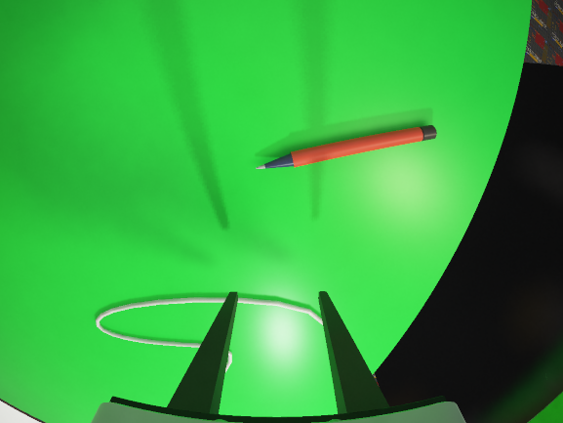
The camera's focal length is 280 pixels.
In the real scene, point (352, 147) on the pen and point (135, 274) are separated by 6.3 in, point to point.
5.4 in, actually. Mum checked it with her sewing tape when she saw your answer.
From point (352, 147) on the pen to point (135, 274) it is 5.4 in.
